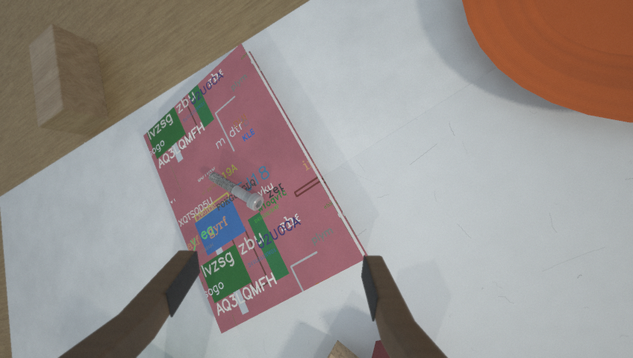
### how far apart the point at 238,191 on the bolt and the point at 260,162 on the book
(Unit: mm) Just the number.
35

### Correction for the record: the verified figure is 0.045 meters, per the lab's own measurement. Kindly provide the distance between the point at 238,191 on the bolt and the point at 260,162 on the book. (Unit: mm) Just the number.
45

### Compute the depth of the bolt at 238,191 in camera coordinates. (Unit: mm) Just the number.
313

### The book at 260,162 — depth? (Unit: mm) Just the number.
323

